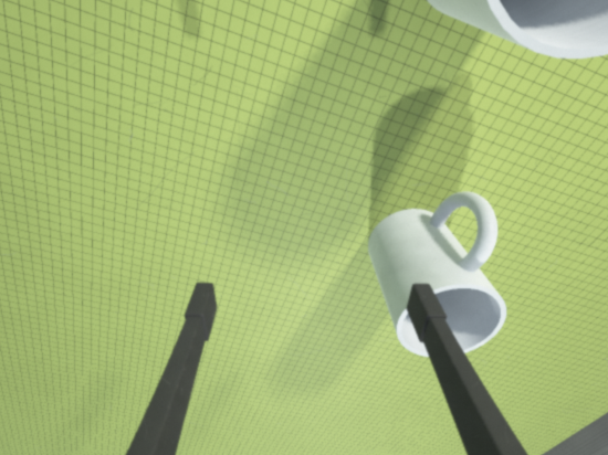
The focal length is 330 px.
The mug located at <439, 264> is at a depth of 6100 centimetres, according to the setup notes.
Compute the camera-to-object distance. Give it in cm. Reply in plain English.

It looks closer to 20.4 centimetres, so I'd double-check that 6100 centimetres.

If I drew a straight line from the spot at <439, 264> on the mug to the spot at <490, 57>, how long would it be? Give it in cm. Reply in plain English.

My estimate is 13.1 centimetres.

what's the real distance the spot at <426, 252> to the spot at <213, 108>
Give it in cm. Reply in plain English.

16.9 centimetres

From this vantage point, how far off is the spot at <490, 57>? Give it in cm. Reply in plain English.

20.6 centimetres or so.

